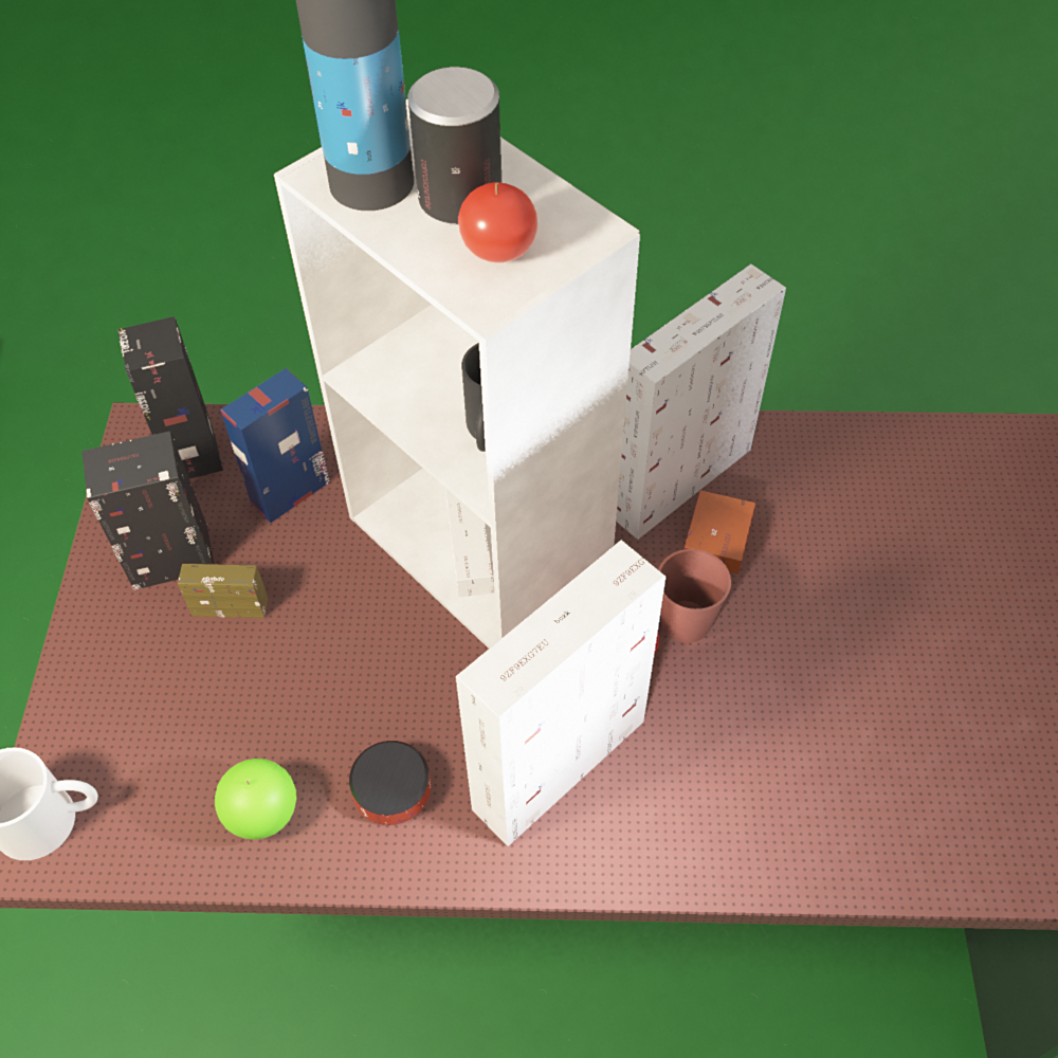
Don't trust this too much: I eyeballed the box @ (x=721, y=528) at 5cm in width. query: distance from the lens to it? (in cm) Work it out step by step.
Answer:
Real size ≈ 6.8 cm
Endpoints: (691, 524), (746, 538)
Size in the image = √((746 - 691)² + (538 - 524)²) = 57 px
Focal length ≈ 1230 px
Depth = focal length × real size / size in the image = 1230 × 6.8 / 57 = 146.7 cm
